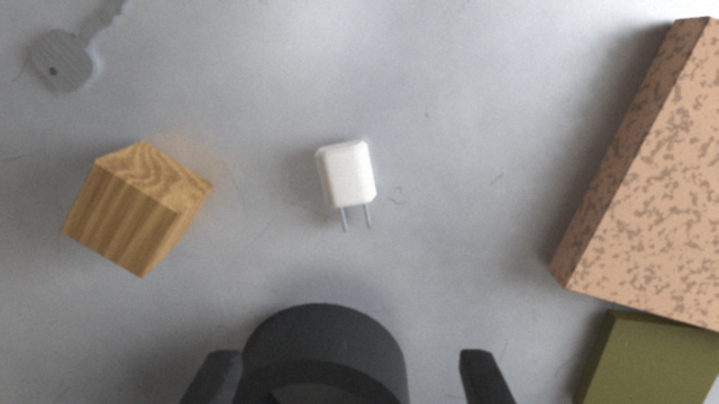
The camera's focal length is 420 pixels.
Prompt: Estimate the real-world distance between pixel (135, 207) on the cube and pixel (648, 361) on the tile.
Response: 287 mm

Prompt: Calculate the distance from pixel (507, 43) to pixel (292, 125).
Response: 110 mm

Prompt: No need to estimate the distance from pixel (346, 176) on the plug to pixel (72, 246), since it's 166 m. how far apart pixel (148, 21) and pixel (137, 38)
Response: 10 mm

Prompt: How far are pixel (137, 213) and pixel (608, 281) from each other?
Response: 228 mm

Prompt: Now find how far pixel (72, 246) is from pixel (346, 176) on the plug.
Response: 166 m can't be right. It looks like about 166 mm.

